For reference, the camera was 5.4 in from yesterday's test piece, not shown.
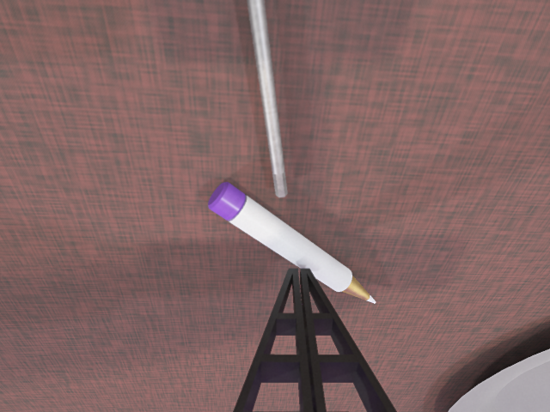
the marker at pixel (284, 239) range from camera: 4.5 in.
